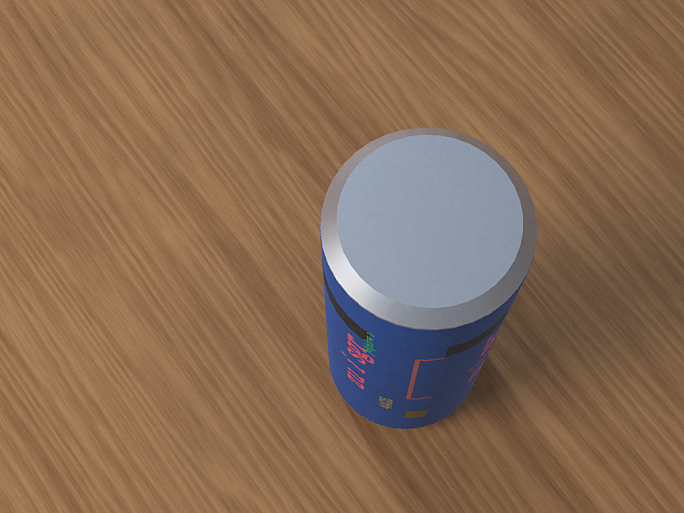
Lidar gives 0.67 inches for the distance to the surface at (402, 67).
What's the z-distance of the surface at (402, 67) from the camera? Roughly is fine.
That 0.67 inches doesn't fit this picture. I'd estimate 17 inches.
